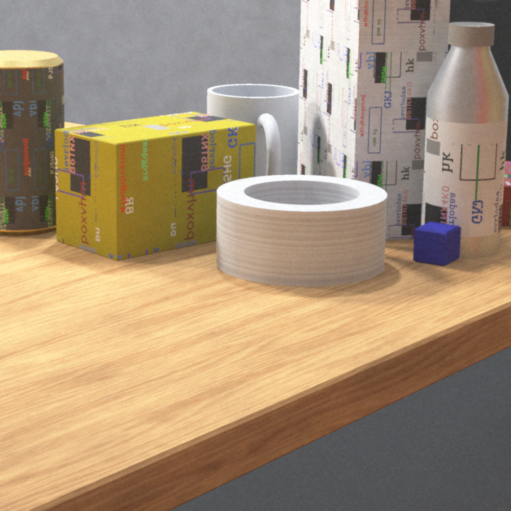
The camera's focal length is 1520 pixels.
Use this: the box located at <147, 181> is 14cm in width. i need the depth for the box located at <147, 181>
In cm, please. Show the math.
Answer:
Real size ≈ 14.0 cm (as stated)
Opposite edges: (55, 198), (255, 173)
Size in pixels = sqrt((255 - 55)^2 + (198 - 173)^2) = 202 px
Distance = focal length * real size / size in pixels = 1520 * 14.0 / 202 = 105.3 cm
